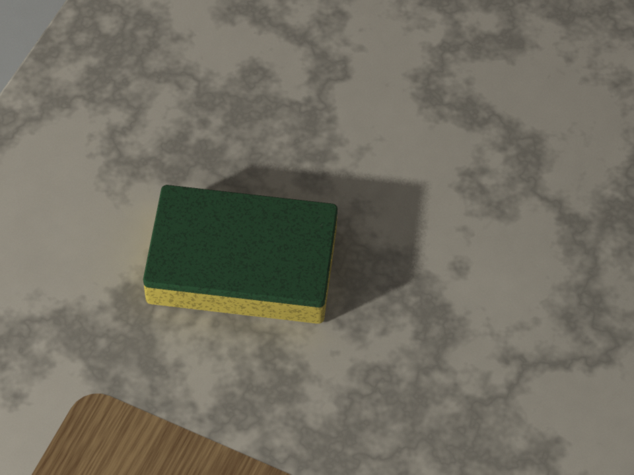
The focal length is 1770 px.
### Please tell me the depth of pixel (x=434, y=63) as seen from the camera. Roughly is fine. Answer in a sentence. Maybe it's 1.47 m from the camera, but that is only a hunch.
I'd say 1.06 m.

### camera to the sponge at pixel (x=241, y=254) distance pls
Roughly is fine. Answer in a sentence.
Its depth is about 0.96 m.

